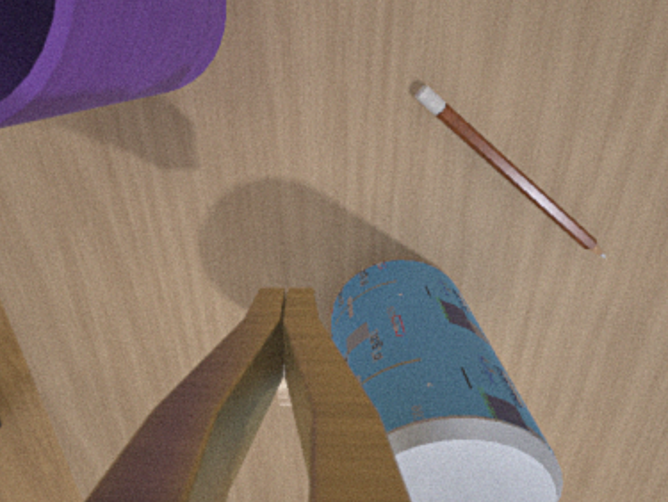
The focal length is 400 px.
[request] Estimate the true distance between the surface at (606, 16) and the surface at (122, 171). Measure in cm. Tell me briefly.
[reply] That's roughly 22.8 cm.
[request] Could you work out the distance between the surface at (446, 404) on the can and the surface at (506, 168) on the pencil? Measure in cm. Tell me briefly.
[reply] About 11.7 cm apart.
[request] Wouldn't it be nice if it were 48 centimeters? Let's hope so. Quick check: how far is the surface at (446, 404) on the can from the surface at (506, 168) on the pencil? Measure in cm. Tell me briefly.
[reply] Roughly 11.7 cm.
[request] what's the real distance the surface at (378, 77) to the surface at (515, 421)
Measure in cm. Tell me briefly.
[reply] Approximately 14.3 cm.
